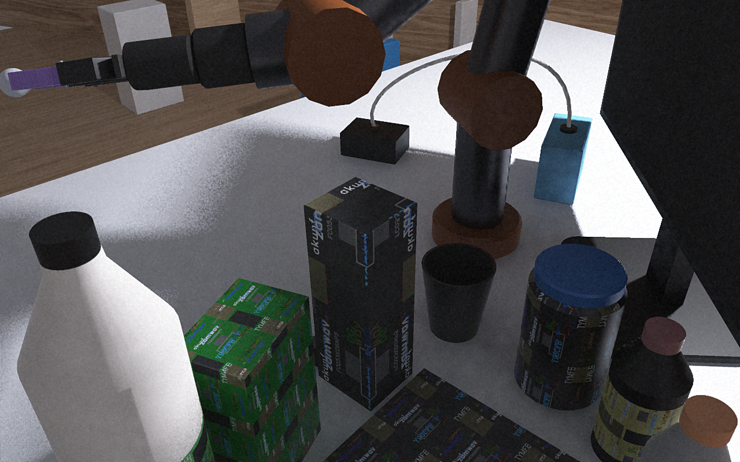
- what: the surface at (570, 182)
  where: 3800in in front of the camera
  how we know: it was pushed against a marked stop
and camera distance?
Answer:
That 3800in doesn't fit this picture. I'd estimate 35.2in.
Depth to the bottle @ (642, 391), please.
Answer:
19.2in.
